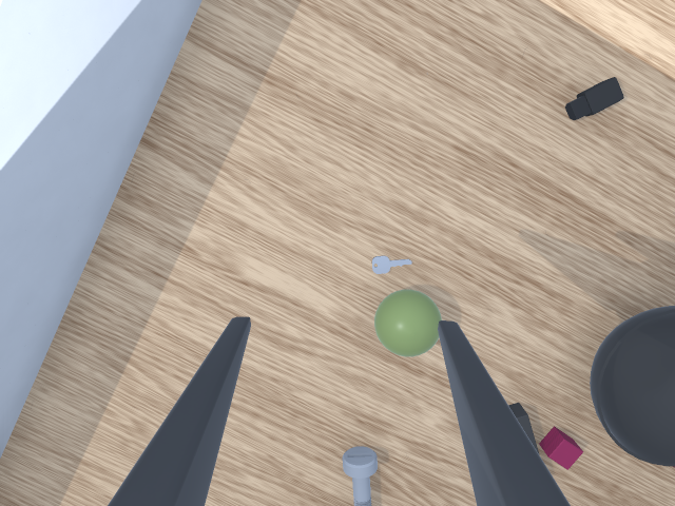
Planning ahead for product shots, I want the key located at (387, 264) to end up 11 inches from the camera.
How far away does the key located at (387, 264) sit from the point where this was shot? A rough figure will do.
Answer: 19 inches
